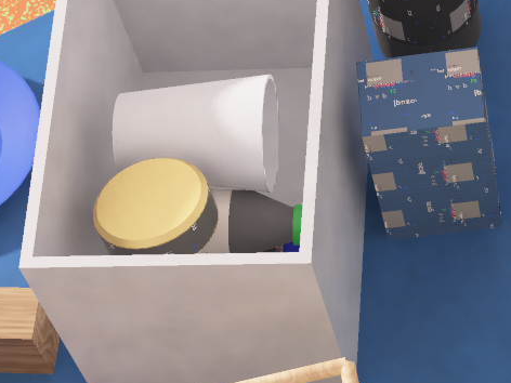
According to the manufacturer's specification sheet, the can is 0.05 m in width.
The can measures 0.05 m across.
